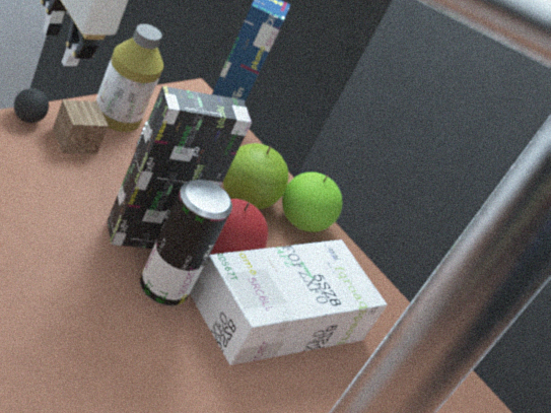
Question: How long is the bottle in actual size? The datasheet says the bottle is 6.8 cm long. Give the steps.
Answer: Physical span = 6.8 cm (as stated)
No estimate is needed, so the answer is 6.8 cm.
